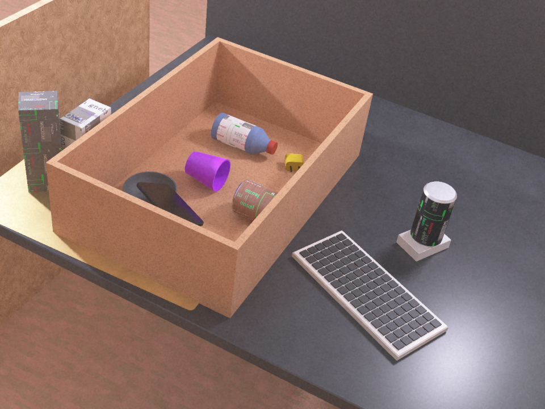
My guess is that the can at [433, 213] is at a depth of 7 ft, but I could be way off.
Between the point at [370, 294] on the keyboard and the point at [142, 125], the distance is 2 ft.
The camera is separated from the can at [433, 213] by 5 ft.
